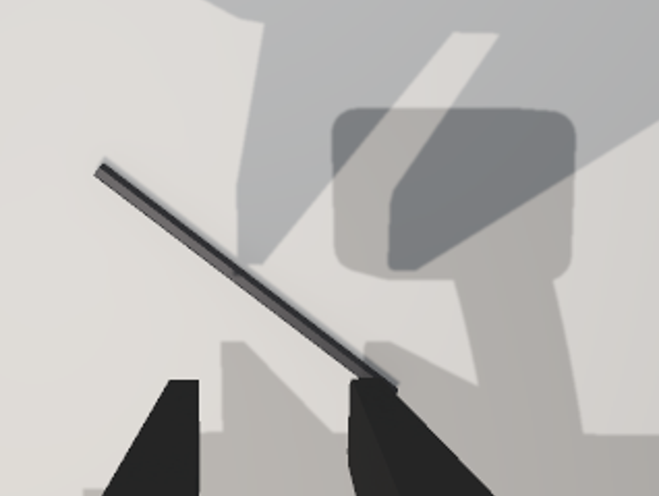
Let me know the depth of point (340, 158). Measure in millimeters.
~166 millimetres.
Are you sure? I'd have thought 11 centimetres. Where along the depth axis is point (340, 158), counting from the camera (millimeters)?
~166 millimetres.
